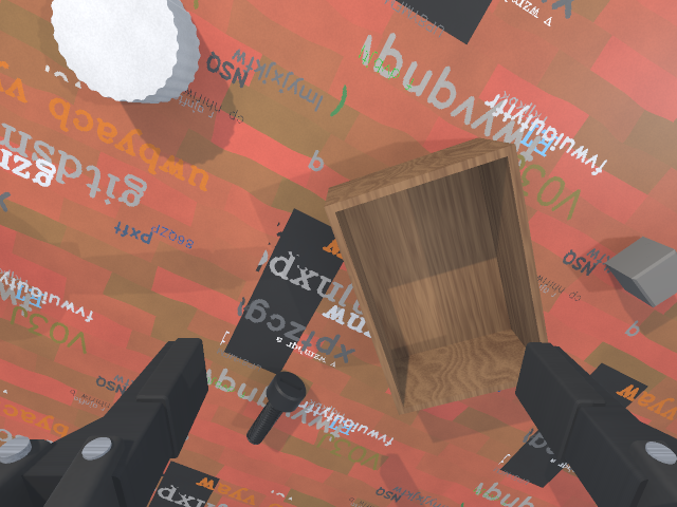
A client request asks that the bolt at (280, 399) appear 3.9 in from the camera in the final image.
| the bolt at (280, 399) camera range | 8.7 in |
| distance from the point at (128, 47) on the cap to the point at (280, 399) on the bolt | 7.6 in |
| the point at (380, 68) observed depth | 6.9 in |
